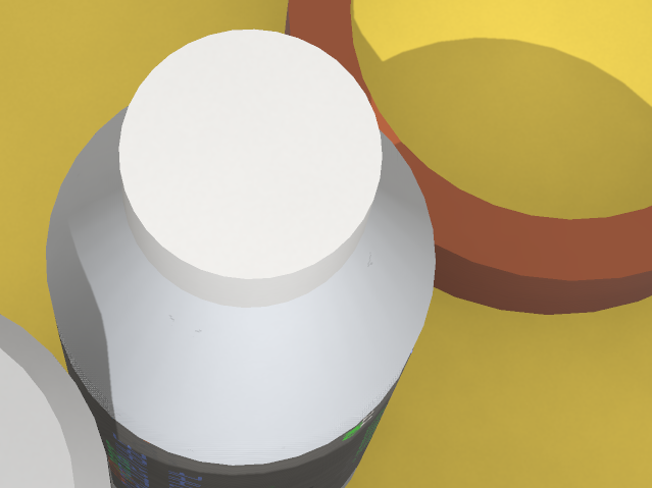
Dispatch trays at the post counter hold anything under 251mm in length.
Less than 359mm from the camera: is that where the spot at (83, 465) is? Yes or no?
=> yes
